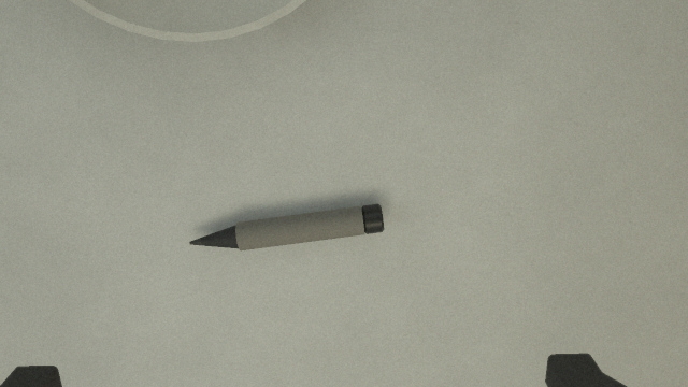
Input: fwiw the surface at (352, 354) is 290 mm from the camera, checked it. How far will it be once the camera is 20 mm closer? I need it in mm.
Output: 270
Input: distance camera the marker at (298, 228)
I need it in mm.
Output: 251
